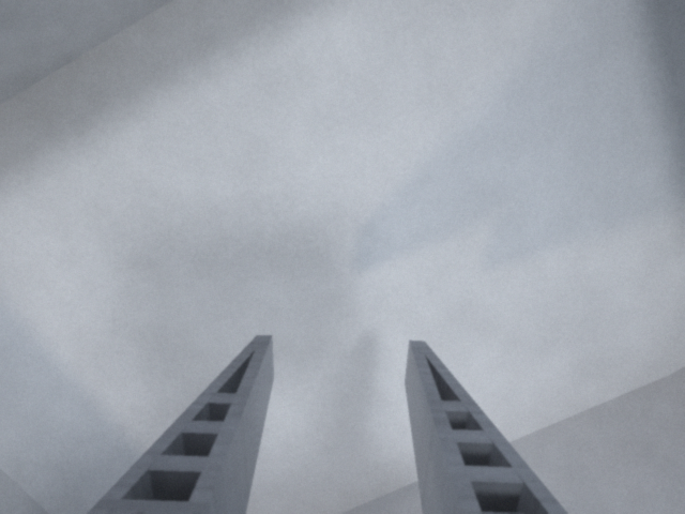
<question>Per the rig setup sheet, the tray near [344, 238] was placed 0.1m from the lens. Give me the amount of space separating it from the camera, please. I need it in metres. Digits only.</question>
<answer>0.1</answer>
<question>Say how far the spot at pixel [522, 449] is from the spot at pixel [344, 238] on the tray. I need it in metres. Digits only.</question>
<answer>0.08</answer>
